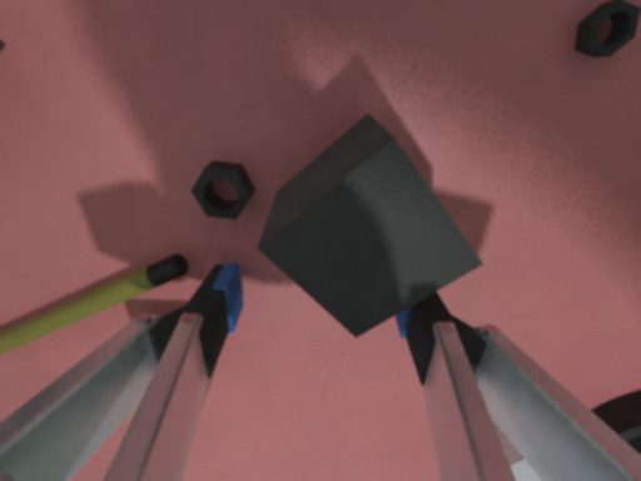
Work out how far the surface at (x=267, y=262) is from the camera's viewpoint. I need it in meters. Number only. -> 0.141
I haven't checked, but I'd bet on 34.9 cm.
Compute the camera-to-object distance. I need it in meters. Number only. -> 0.141
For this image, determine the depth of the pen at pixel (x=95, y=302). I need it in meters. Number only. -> 0.139
